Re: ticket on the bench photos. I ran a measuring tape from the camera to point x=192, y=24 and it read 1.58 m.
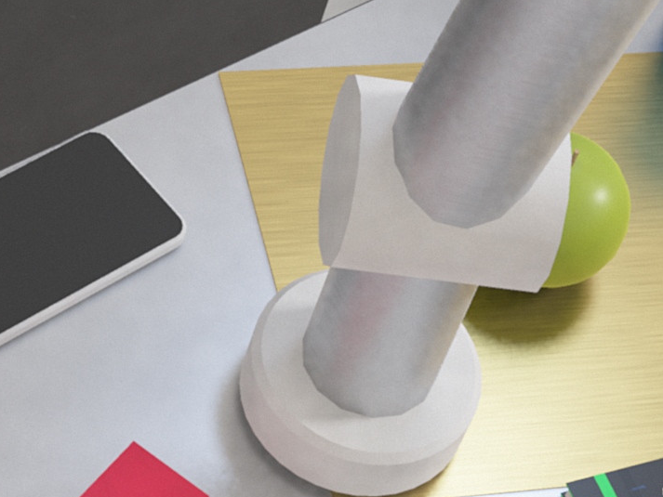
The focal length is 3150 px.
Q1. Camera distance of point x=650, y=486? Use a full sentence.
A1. Along the camera's viewing axis, point x=650, y=486 is 1.09 m out.

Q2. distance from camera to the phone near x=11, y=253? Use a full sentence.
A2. The depth of the phone near x=11, y=253 is 1.1 m.

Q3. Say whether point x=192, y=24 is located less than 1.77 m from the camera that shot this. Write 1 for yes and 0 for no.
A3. 1

